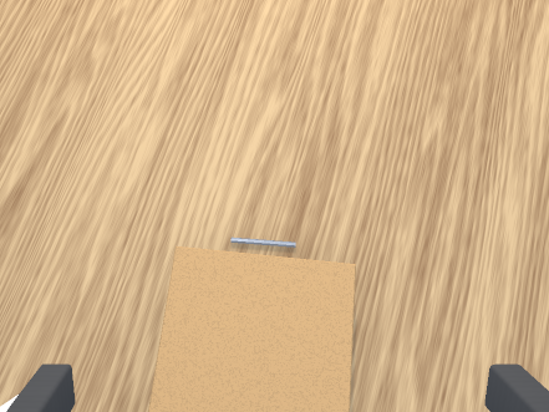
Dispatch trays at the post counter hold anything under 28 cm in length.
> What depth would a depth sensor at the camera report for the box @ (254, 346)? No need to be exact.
28 cm
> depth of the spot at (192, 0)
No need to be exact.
41 cm
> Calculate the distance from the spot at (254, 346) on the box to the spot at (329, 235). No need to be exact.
10 cm
